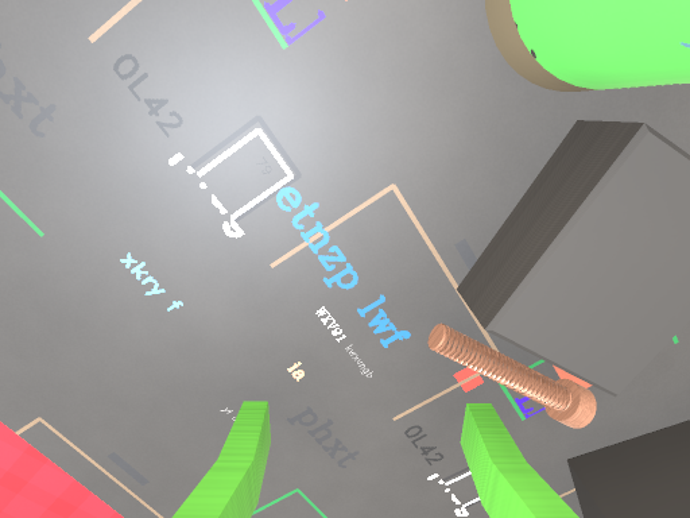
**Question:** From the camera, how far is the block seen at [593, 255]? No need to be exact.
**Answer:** Looks like 10 centimeters.

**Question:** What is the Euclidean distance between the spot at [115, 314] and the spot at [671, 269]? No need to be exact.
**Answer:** About 17 centimeters, straight-line.

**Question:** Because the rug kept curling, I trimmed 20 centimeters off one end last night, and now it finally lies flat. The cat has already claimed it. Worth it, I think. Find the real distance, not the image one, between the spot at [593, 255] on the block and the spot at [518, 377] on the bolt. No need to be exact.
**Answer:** 5 centimeters

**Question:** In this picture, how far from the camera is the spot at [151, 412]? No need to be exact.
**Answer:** Close to 15 centimeters.

